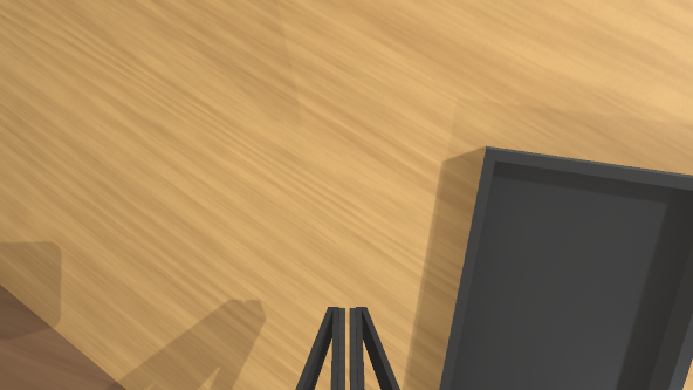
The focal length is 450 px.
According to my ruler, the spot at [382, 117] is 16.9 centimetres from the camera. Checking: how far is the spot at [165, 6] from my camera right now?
about 18.8 centimetres
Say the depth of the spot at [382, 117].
16.9 centimetres
